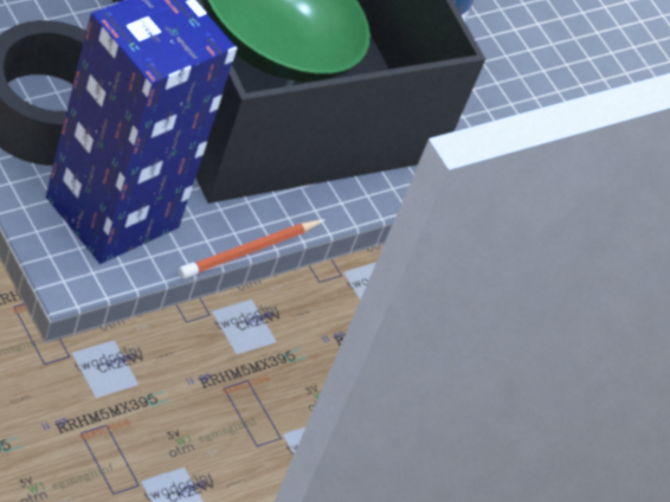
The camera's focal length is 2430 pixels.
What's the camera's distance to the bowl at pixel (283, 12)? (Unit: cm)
It's roughly 193 centimetres from the lens.

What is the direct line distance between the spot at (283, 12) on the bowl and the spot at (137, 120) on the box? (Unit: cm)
The distance is about 33 centimetres.

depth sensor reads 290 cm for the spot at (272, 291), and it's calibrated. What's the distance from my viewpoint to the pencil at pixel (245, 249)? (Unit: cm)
178 centimetres.

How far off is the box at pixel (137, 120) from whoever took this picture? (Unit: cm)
162 centimetres.

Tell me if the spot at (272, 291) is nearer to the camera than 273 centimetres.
No

